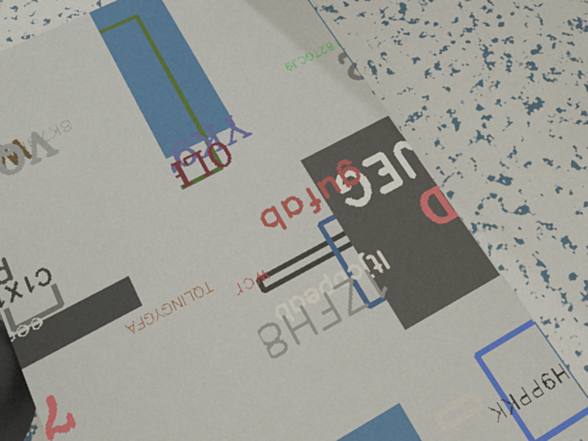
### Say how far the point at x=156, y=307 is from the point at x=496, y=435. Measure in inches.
4.4 inches

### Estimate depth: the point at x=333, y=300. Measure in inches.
7.2 inches

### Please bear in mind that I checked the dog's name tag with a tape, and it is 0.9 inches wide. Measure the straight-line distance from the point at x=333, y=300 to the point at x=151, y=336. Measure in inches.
2.3 inches

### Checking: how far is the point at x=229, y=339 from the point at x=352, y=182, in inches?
2.7 inches

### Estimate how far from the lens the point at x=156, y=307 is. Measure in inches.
7.2 inches

